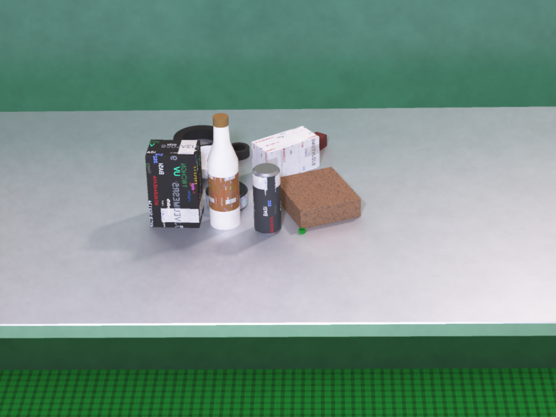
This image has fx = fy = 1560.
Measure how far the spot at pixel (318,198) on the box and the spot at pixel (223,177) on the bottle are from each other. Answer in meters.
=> 0.2 metres
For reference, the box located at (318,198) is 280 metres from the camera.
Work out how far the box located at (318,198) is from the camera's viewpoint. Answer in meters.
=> About 3.07 metres, going by the photo. Is 280 metres a typo?
